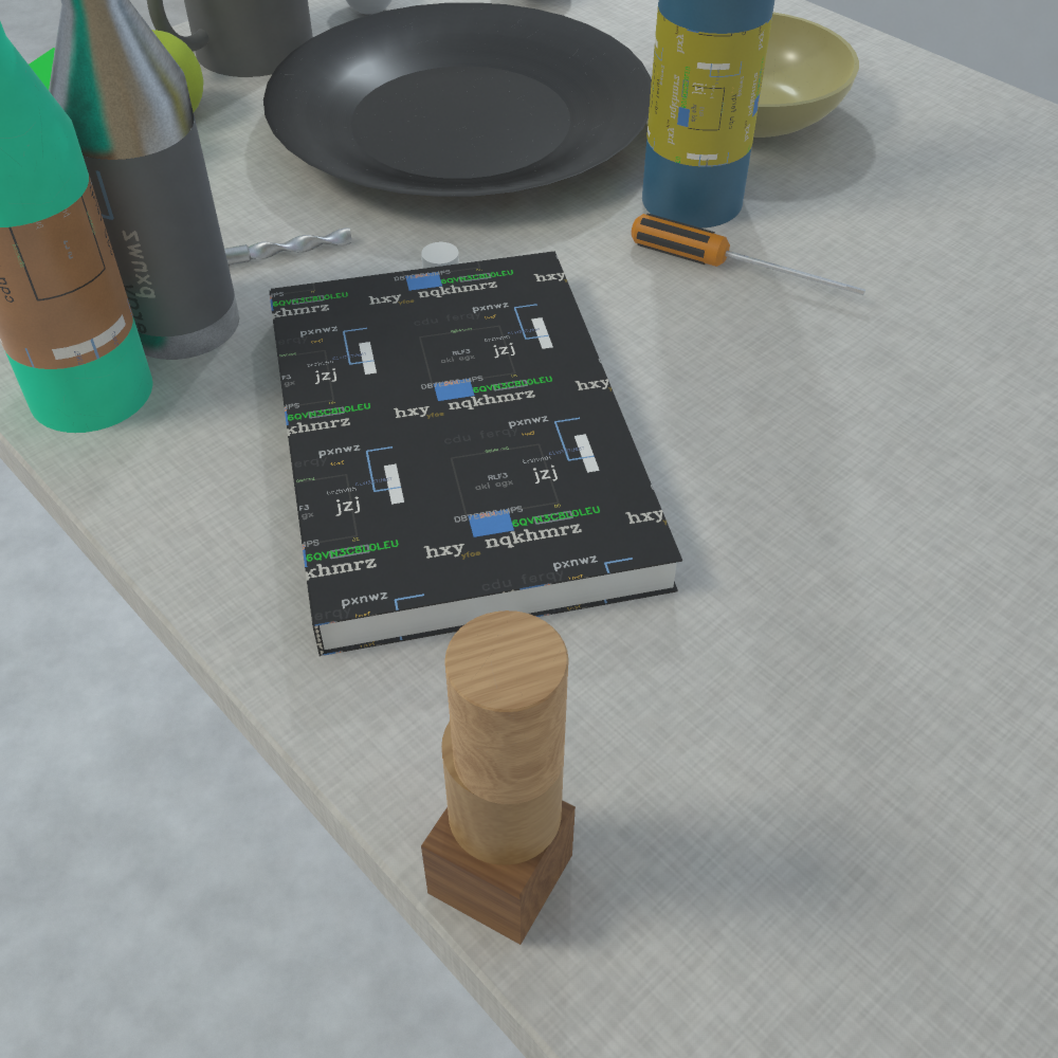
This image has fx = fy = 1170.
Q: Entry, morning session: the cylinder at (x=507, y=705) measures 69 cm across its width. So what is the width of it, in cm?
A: I think there's been a mix-up: it looks like 3.2 cm, not 69 cm.
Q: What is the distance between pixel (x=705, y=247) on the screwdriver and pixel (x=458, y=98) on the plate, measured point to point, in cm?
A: About 23.1 cm.
